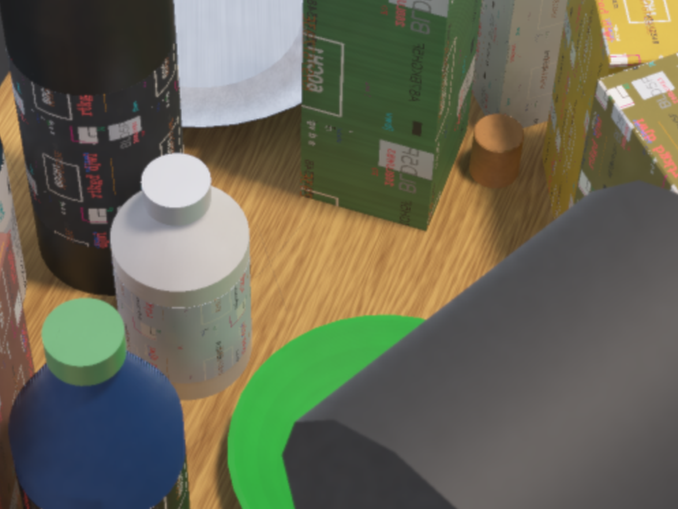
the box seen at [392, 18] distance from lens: 35.3 inches
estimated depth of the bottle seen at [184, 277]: 34.4 inches
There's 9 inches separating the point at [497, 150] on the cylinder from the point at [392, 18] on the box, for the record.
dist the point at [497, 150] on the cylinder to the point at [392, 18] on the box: 9 inches
